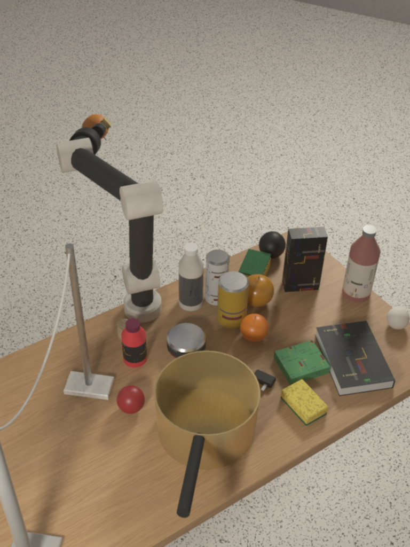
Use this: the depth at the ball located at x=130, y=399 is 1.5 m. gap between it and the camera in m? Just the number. 1.5
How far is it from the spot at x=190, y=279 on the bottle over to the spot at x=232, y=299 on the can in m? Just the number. 0.11
